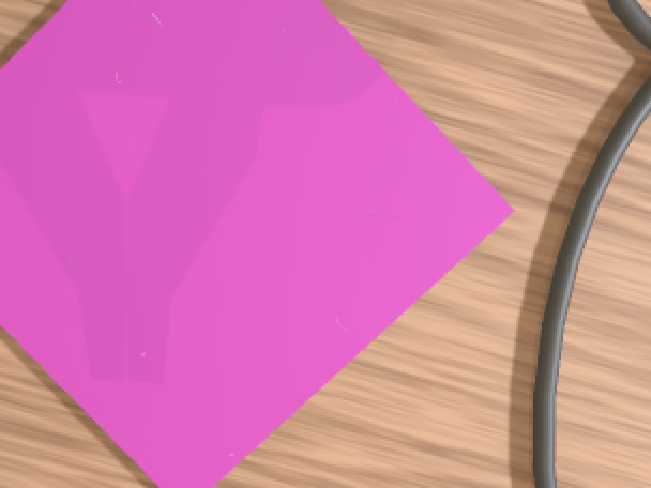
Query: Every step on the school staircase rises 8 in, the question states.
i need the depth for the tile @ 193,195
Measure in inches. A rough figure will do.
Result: approximately 8 in
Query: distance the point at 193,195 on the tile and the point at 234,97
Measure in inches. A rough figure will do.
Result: approximately 1 in
